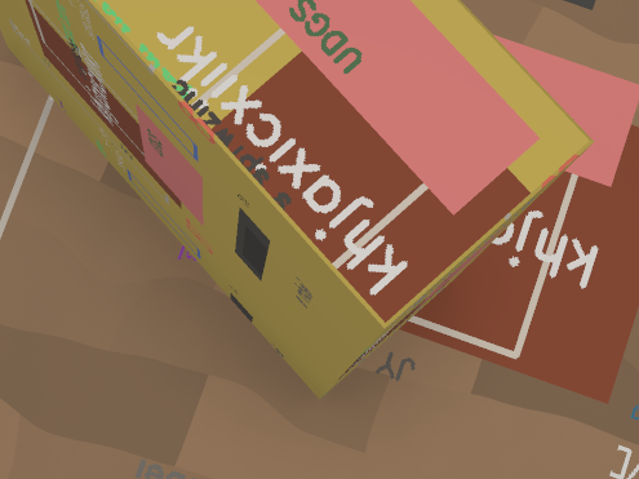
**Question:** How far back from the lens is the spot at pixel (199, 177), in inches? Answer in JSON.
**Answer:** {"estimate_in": 16.9}

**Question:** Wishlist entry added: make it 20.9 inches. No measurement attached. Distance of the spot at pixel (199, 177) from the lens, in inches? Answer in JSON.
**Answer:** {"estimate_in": 16.9}

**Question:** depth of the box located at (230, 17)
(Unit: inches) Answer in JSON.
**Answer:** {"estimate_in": 14.7}

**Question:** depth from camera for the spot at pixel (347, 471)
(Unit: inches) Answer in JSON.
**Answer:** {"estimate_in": 22.6}

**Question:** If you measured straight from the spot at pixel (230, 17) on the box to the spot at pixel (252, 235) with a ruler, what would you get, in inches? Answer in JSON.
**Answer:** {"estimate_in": 2.8}

